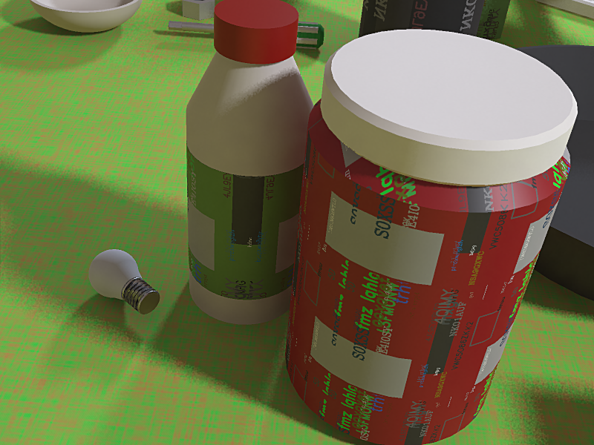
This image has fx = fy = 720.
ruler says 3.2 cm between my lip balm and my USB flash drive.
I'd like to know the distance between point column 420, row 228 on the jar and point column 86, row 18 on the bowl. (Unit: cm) 38.8 cm
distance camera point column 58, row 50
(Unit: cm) 51.6 cm
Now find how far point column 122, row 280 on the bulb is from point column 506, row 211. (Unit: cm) 17.3 cm
